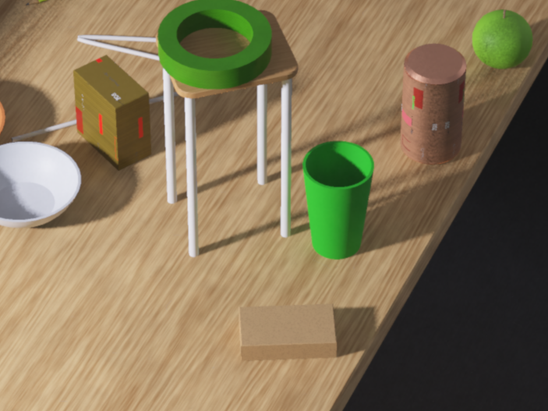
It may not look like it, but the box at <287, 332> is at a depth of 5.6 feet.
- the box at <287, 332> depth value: 5.6 feet.
